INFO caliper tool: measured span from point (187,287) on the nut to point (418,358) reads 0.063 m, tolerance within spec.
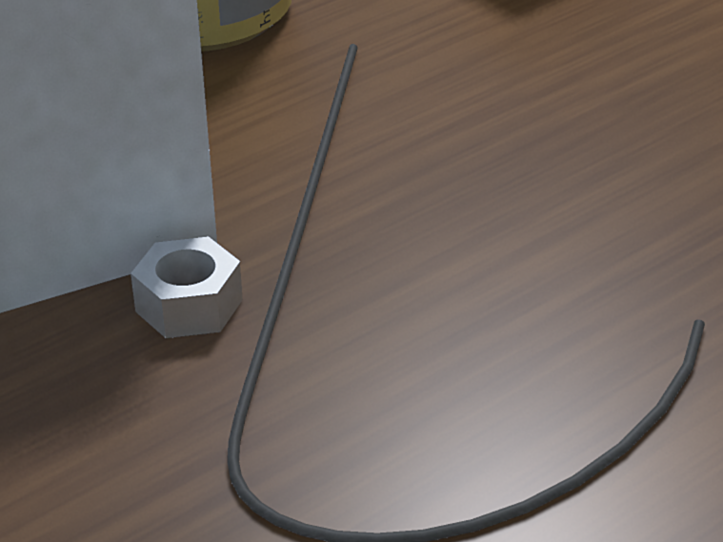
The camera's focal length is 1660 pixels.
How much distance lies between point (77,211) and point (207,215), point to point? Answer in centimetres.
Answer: 3.8 centimetres
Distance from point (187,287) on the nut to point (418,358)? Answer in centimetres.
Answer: 6.3 centimetres
